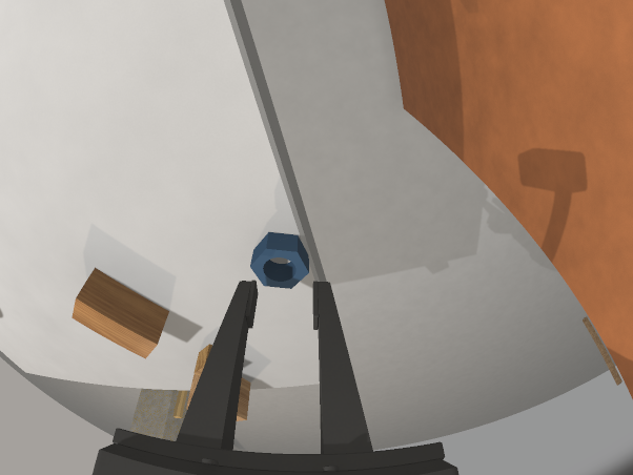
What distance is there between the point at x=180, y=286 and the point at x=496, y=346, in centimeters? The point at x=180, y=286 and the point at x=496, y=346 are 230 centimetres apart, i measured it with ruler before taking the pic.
The stated value is 230 centimetres.

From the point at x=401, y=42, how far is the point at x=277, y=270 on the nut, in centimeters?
It comes to 80.3 centimetres.

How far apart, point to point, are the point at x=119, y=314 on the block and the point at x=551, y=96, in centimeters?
44 centimetres

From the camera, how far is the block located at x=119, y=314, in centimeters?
That's 16.3 centimetres.

